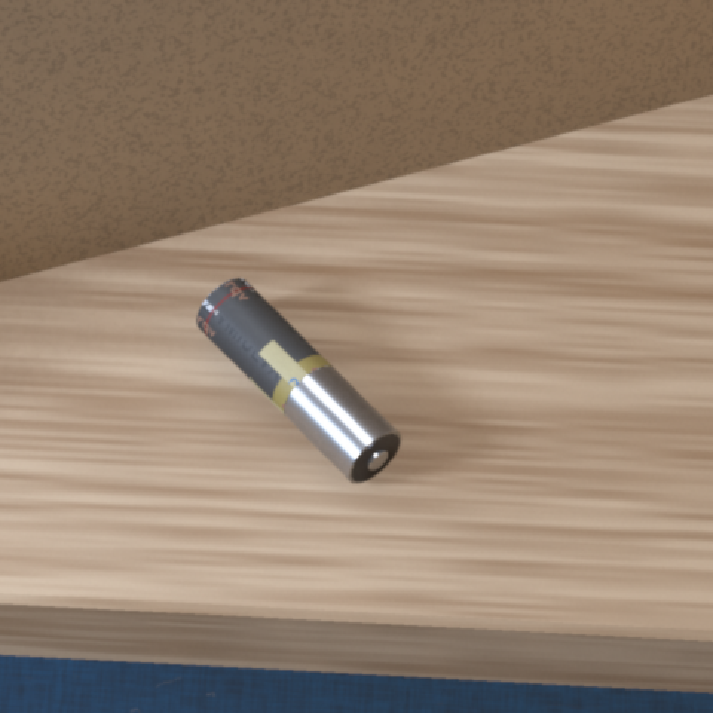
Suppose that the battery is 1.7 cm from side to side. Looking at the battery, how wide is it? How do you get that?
Real size ≈ 1.7 cm, as given
So the width is 1.7 cm.
